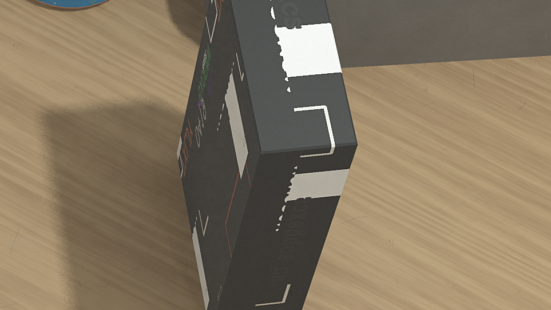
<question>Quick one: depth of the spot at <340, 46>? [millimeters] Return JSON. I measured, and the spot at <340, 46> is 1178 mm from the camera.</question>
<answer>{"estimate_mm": 1178}</answer>
